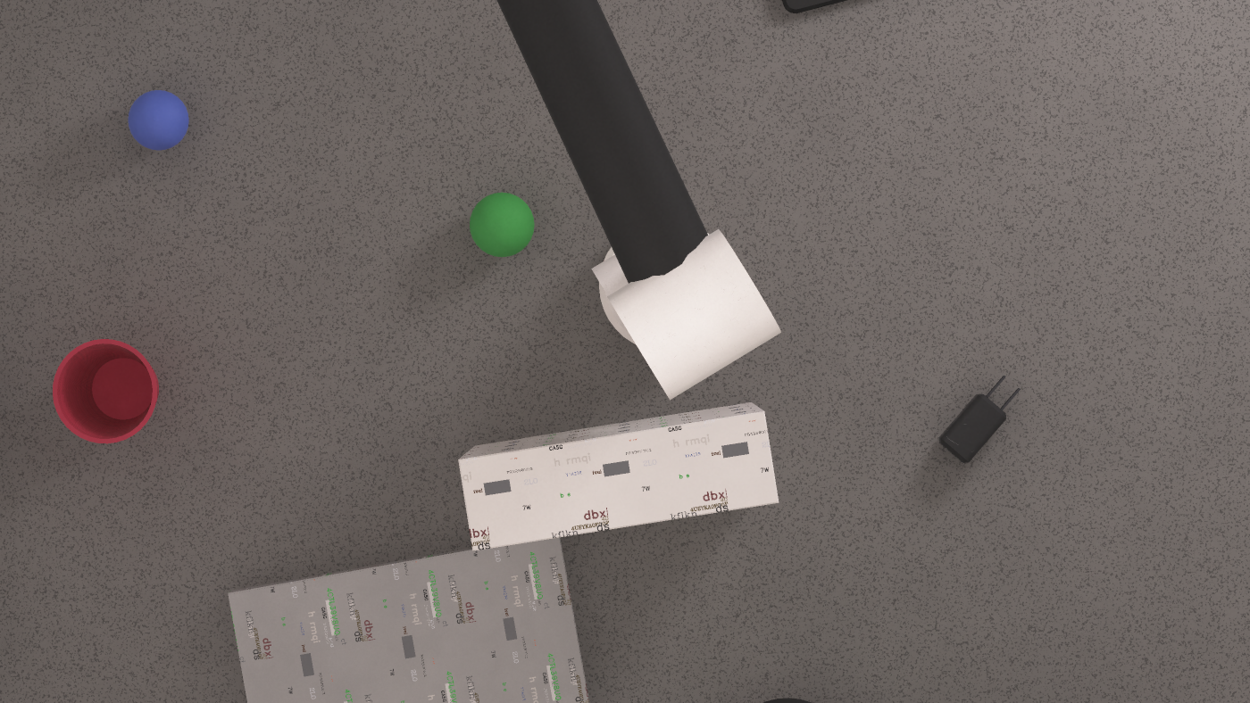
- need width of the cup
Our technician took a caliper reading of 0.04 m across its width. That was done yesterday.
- 0.04 m.
